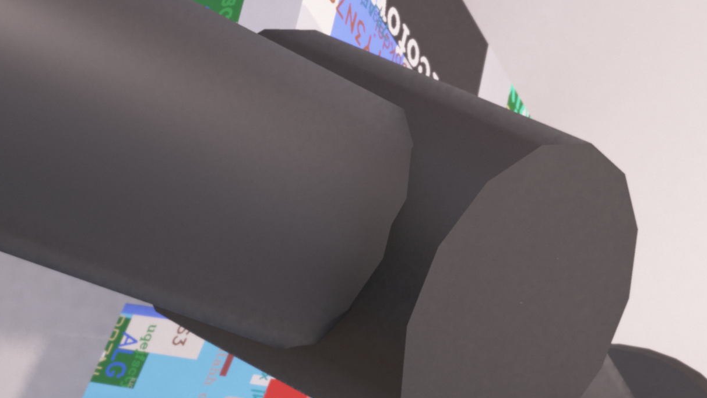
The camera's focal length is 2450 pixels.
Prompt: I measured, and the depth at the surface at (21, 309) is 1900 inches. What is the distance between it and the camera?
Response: About 36.4 inches, going by the photo. Is 1900 inches a typo?

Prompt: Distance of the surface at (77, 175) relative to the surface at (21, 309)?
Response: About 17.1 inches

